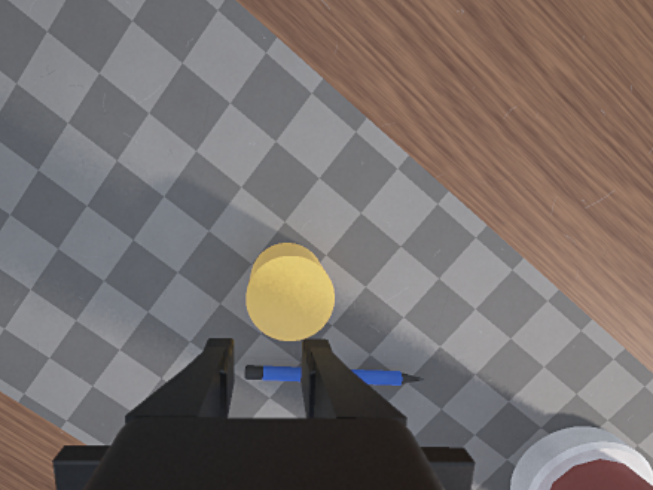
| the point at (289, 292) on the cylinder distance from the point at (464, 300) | 5 in |
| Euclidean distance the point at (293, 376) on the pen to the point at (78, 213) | 6.6 in |
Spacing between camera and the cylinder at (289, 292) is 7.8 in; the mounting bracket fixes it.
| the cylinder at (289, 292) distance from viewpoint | 7.8 in |
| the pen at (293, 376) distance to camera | 9.7 in |
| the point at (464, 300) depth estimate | 10.4 in |
